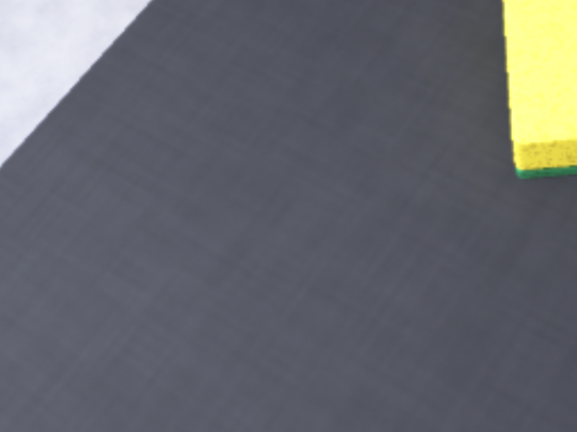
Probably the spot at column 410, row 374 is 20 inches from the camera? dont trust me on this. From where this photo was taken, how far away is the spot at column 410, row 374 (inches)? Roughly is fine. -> about 15 inches
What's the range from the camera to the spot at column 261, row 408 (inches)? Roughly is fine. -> about 16 inches
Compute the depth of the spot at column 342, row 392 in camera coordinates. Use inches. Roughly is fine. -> about 15 inches
